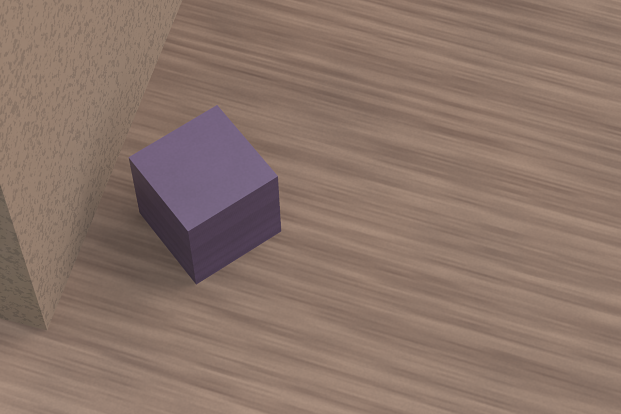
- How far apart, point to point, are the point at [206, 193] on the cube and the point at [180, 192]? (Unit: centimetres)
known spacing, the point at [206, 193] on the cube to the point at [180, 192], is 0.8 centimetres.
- Based on your figure, 0.8 centimetres.
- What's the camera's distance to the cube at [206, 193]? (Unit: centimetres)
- Depth: 51.2 centimetres.
